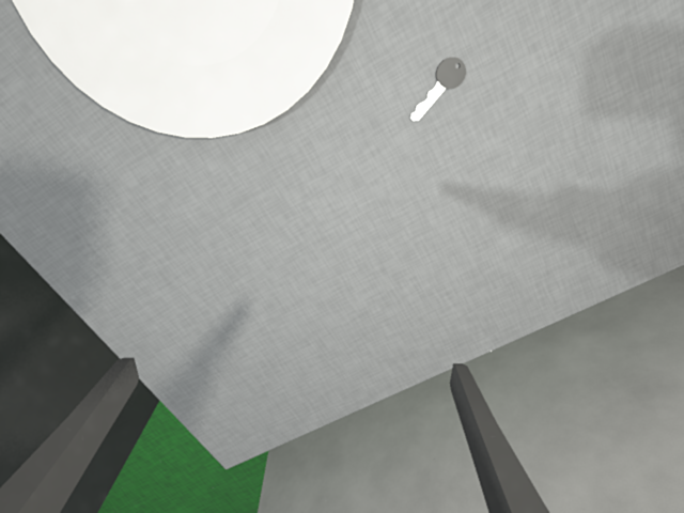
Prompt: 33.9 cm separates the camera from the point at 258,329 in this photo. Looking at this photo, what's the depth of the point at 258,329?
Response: 33.9 cm.

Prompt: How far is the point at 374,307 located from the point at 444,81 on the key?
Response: 17.3 cm.

